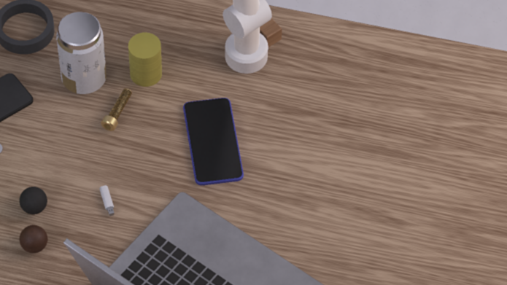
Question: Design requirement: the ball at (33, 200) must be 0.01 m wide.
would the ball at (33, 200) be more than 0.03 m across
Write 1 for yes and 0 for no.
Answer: 1

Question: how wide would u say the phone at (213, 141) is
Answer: It's about 0.08 m across.

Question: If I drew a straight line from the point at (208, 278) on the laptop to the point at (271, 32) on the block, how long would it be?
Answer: Roughly 0.46 m in a straight line.

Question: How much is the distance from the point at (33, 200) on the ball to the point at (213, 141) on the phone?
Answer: About 0.3 m.

